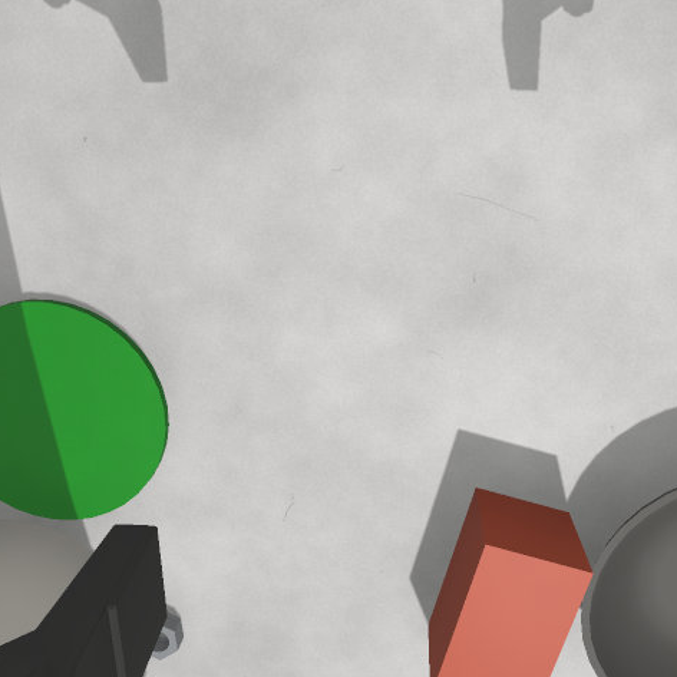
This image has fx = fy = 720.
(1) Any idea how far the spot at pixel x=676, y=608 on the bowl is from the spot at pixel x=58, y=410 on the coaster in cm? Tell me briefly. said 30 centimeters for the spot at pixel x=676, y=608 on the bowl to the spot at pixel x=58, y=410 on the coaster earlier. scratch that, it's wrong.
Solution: approx 24.6 centimeters
